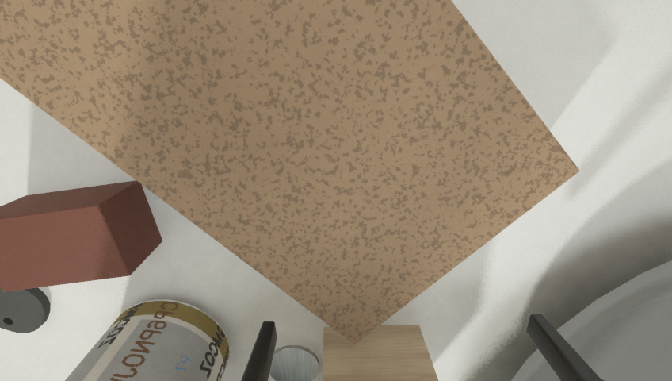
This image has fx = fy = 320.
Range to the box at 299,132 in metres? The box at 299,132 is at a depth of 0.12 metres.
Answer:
0.12 metres
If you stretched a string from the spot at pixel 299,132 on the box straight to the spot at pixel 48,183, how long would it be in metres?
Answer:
Approximately 0.14 metres
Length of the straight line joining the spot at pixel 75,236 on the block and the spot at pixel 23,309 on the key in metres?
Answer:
Approximately 0.09 metres
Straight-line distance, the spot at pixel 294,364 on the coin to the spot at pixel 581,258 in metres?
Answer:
Approximately 0.18 metres
